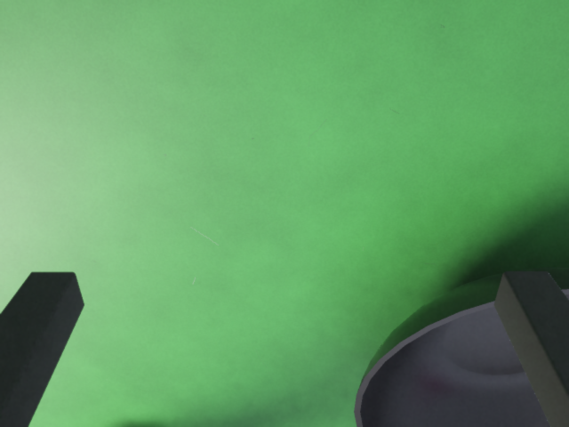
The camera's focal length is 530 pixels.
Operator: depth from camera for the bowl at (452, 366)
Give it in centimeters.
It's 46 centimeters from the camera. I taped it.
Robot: 46 centimeters
